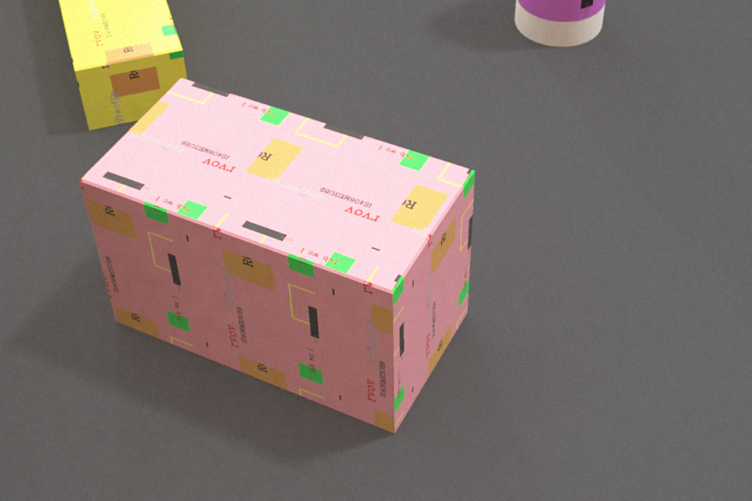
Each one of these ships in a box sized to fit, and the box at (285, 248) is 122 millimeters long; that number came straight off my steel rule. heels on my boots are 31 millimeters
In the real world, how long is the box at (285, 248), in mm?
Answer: 122 millimeters
